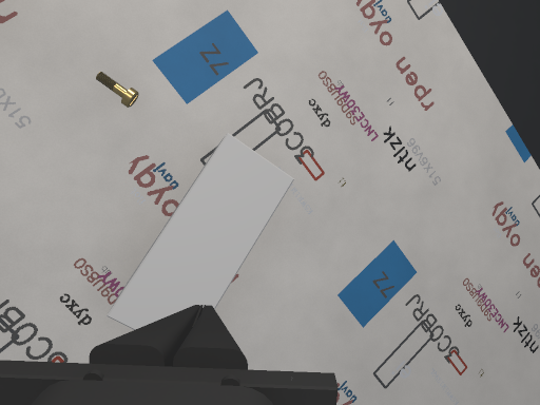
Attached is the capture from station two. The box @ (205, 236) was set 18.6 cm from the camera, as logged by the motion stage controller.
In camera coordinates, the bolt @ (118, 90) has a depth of 20.8 cm.
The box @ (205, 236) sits 18.6 cm from the camera.
